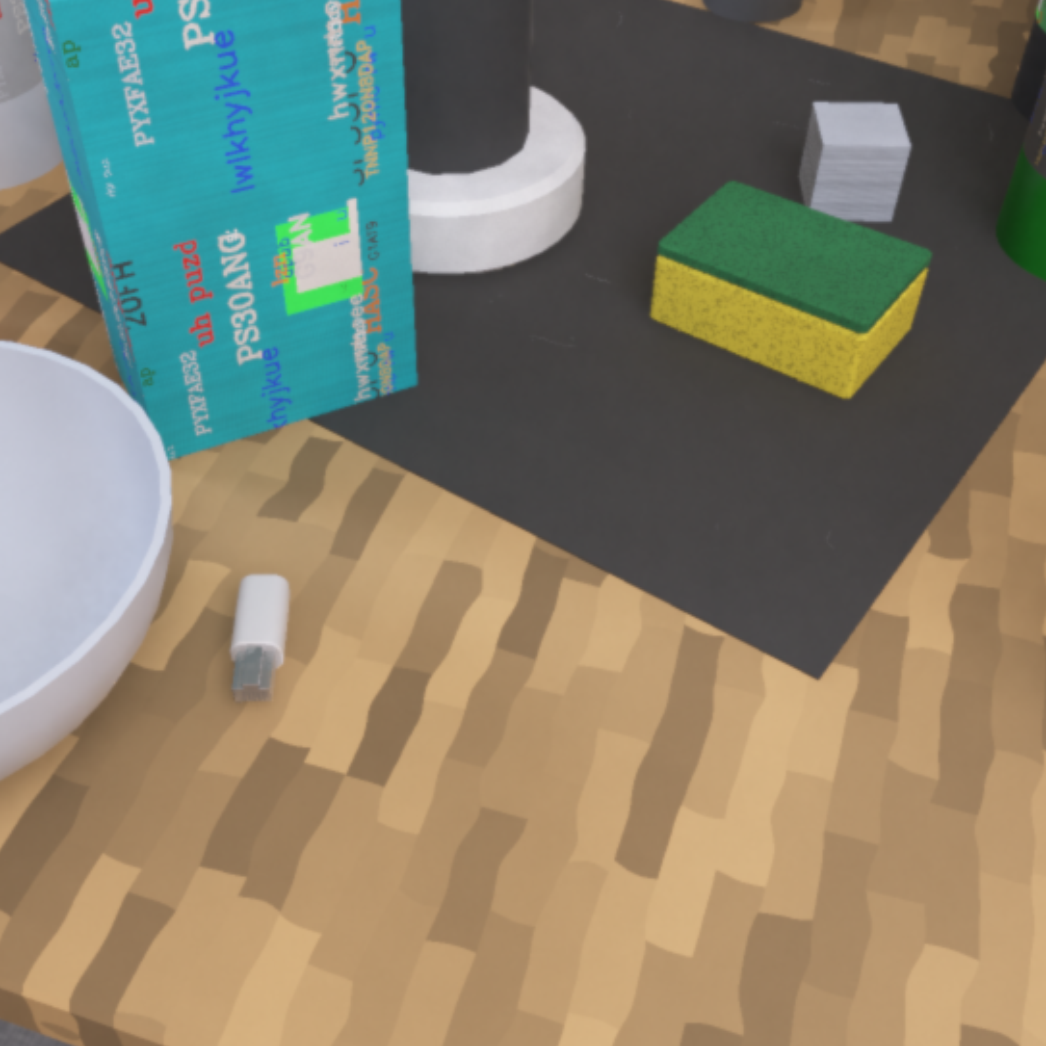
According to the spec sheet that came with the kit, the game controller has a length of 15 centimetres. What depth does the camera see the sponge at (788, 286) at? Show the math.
True size: about 10.0 cm
Endpoints: (659, 243), (906, 331)
Size in pixels = sqrt((906 - 659)^2 + (331 - 243)^2) = 262 px
Focal length: about 1320 px
Depth = focal length * true size / size in pixels = 1320 * 10.0 / 262 = 50.4 cm
